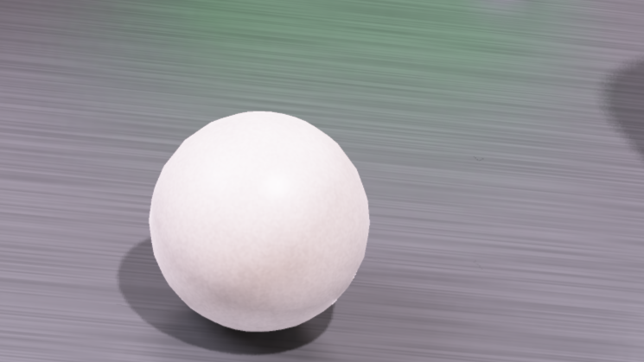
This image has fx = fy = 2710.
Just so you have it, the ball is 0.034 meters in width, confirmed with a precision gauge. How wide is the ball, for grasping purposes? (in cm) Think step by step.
Physical span ≈ 3.4 cm (from the question)
No estimate is needed, so the answer is 3.4 cm.
